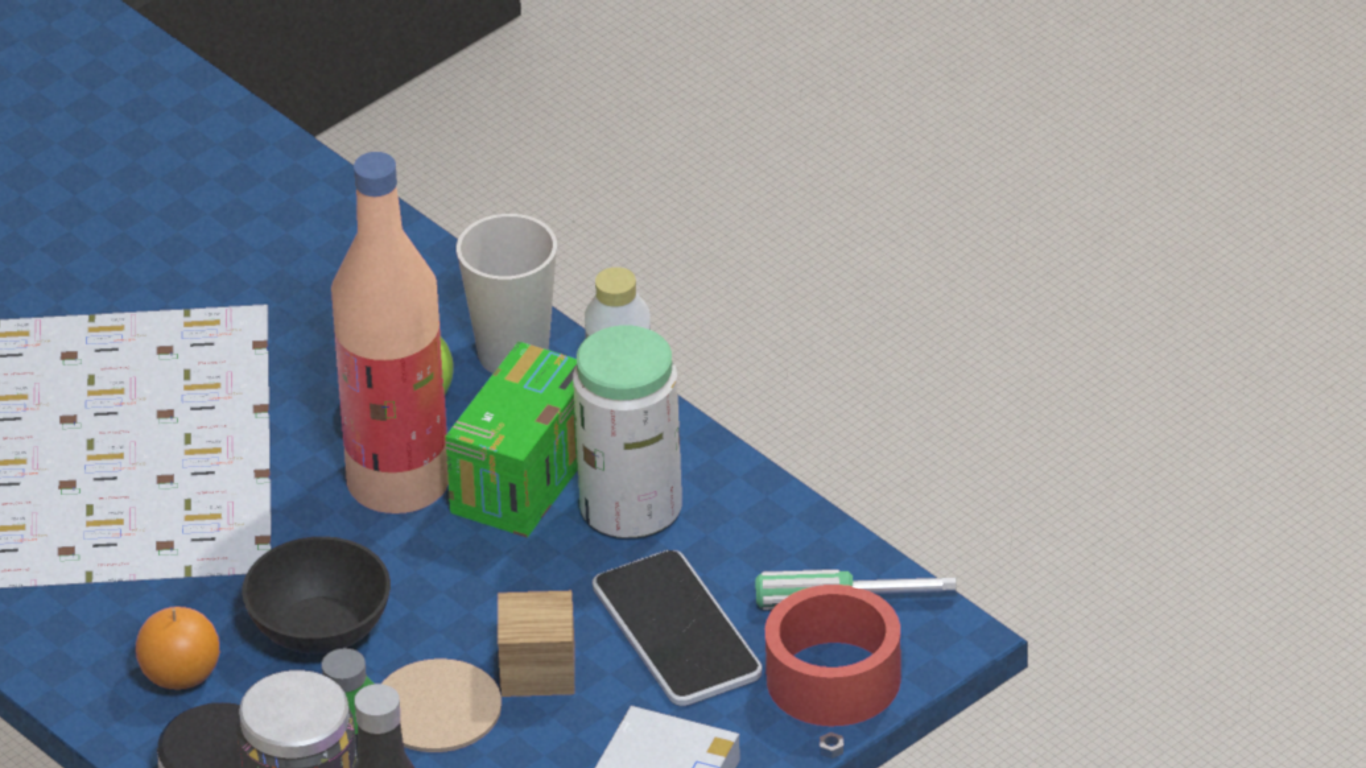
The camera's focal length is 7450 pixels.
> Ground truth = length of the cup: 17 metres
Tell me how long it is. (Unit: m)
17 metres can't be right. It looks like about 0.1 metres.
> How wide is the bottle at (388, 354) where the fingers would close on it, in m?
Around 0.07 metres
